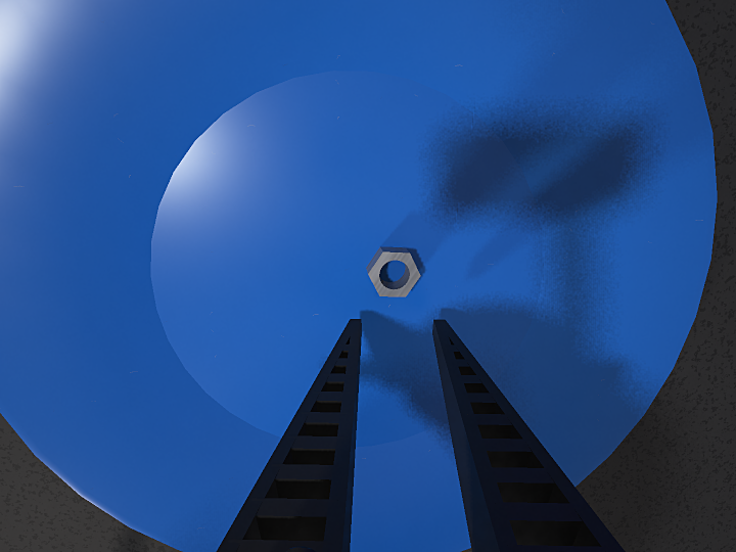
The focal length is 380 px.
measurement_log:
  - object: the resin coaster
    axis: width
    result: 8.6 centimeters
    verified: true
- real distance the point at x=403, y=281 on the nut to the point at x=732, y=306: 14.6 centimeters
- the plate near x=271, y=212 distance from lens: 13 centimeters
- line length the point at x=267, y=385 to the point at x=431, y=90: 12.2 centimeters
